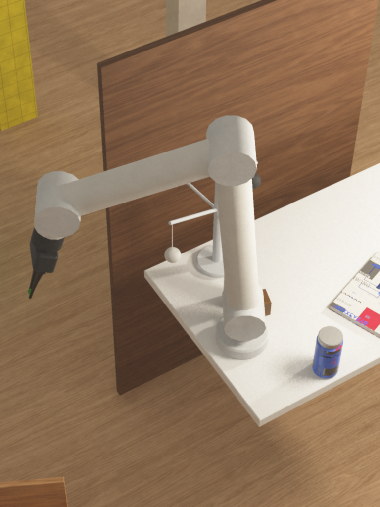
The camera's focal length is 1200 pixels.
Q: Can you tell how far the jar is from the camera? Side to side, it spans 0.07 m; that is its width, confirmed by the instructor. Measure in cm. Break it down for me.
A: Physical size = 7.0 cm (your figure)
Edges: (315, 350), (341, 354)
Size in pixels = √((341 − 315)² + (354 − 350)²) = 26 px
Distance = focal length × physical size ÷ size in pixels = 1200 × 7.0 ÷ 26 = 323.1 cm
